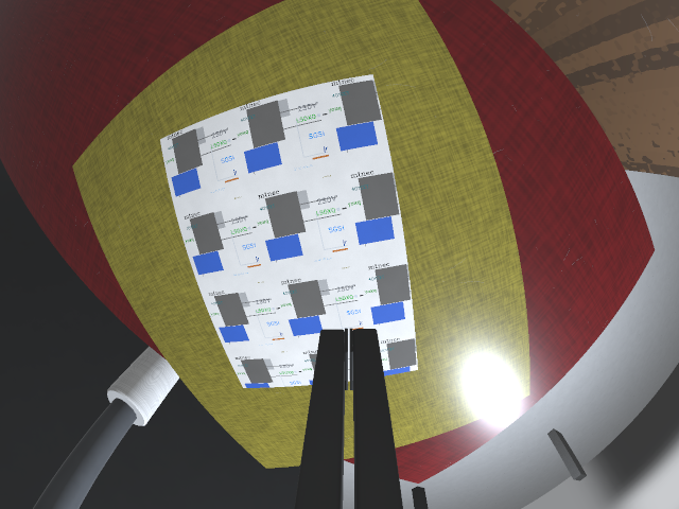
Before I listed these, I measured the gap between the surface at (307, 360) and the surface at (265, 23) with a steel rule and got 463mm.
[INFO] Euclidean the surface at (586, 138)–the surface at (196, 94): 549mm.
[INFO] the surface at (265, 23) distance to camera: 252mm.
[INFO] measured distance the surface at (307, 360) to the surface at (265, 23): 463mm.
